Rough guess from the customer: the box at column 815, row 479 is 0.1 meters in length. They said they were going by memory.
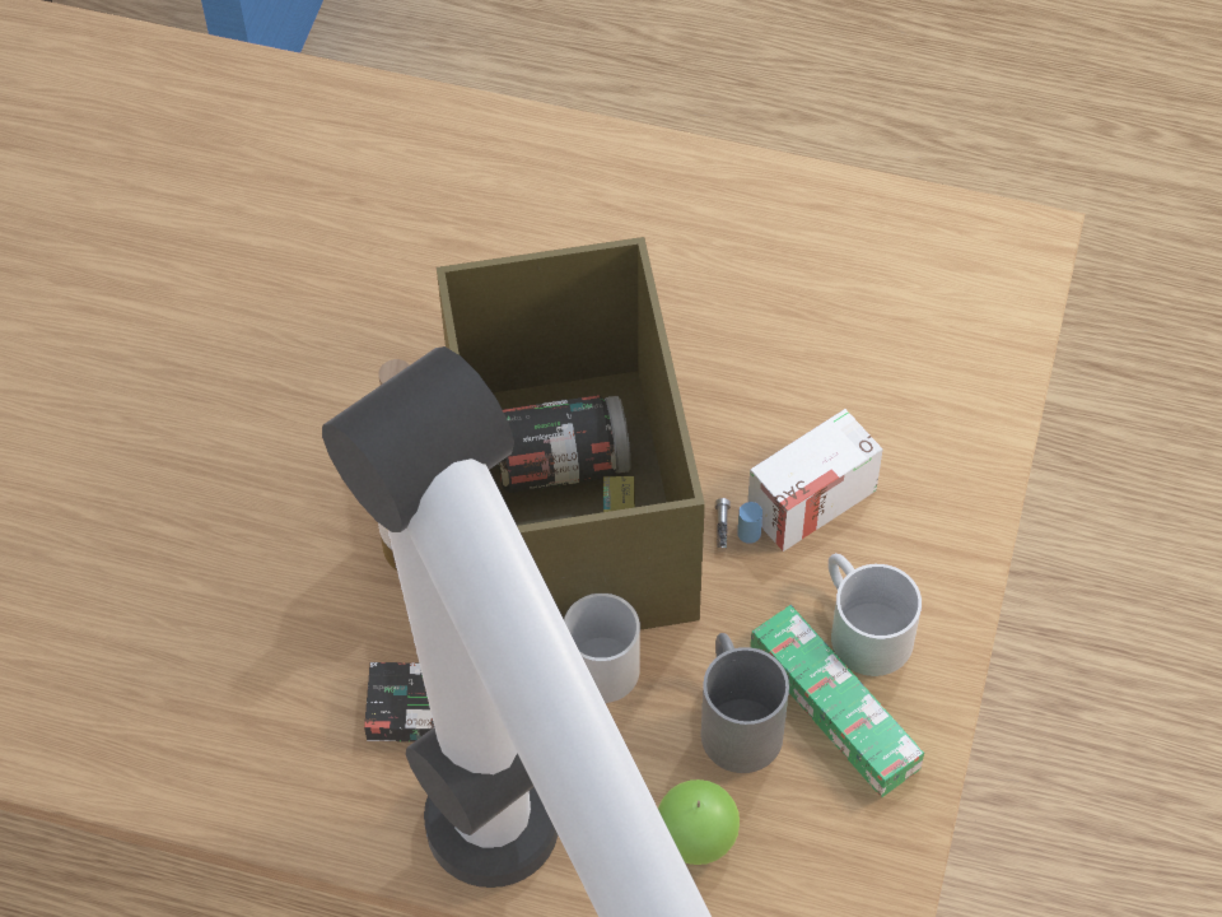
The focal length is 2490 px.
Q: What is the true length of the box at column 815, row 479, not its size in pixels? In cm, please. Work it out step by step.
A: Depth ≈ 240.6 cm
Endpoints: (763, 512), (874, 440)
Apparent size = sqrt((874 - 763)^2 + (512 - 440)^2) = 132 px
Physical size = depth * apparent size / focal length = 240.6 * 132 / 2490 = 12.8 cm
